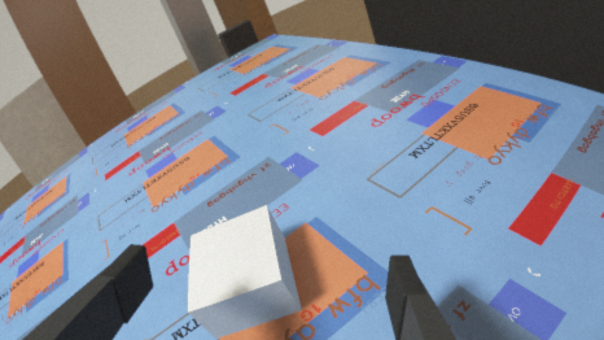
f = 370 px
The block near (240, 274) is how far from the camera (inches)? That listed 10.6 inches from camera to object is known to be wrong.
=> 6.6
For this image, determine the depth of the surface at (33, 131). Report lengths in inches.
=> 85.4
